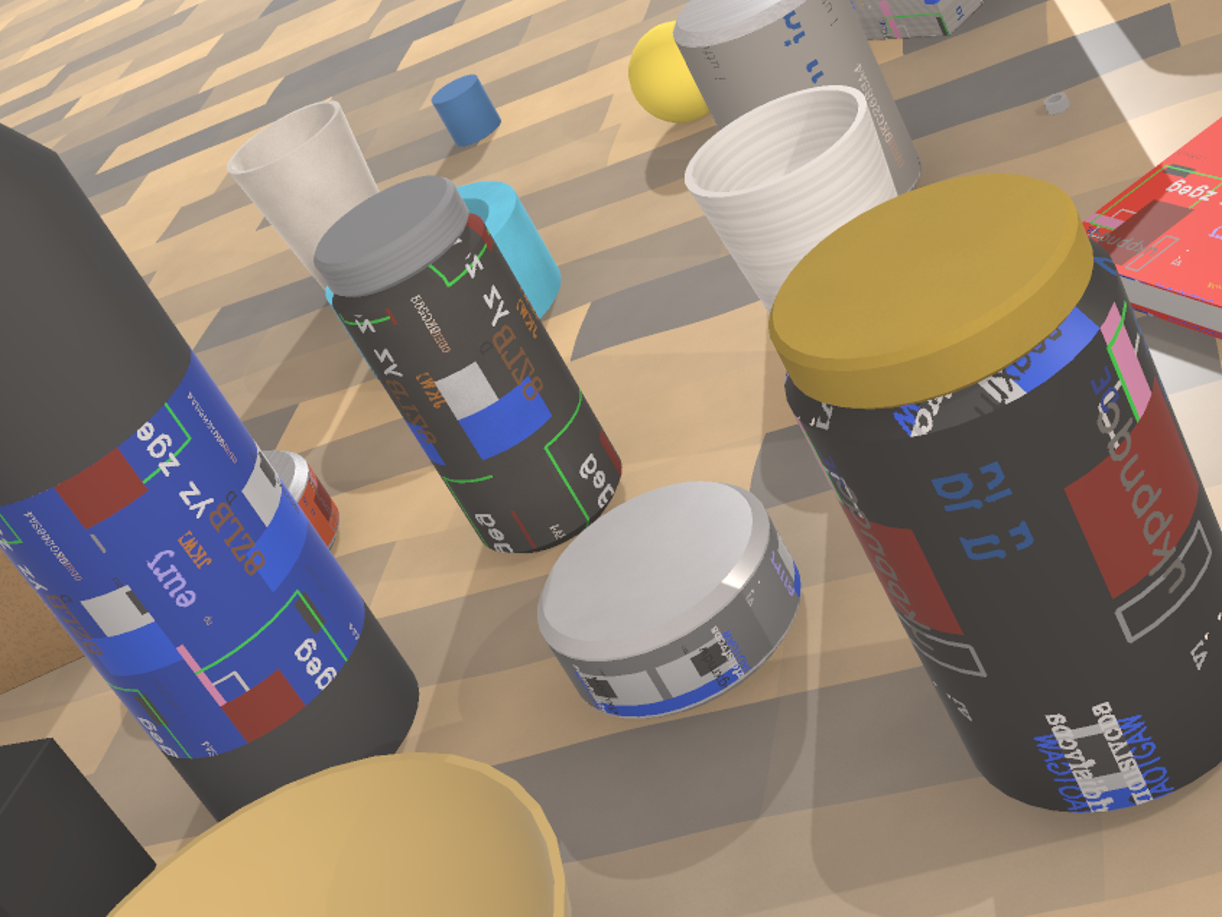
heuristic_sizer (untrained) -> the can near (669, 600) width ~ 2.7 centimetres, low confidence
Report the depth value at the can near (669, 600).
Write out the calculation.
Actual span ≈ 8.2 cm
Opposite edges: (562, 665), (779, 535)
Apparent span = sqrt((779 - 562)^2 + (665 - 535)^2) = 253 px
Focal length ≈ 1870 px
Distance from the camera = focal length * actual span / apparent span = 1870 * 8.2 / 253 = 60.6 cm
